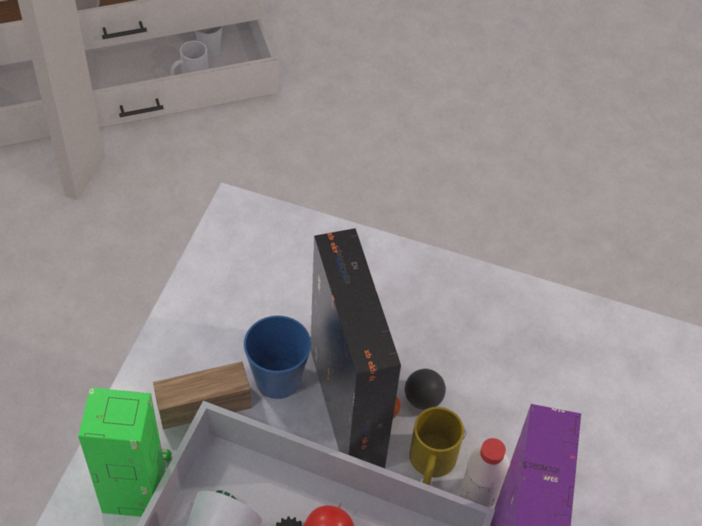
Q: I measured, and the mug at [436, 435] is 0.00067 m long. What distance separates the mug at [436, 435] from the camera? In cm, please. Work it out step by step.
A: 0.00067 m can't be right, so I'll go by the picture.
Physical size ≈ 10.5 cm
Opposite edges: (425, 483), (444, 407)
Apparent size = sqrt((444 - 425)^2 + (483 - 407)^2) = 78 px
Focal length ≈ 1170 px
Distance = focal length * physical size / apparent size = 1170 * 10.5 / 78 = 157.5 cm
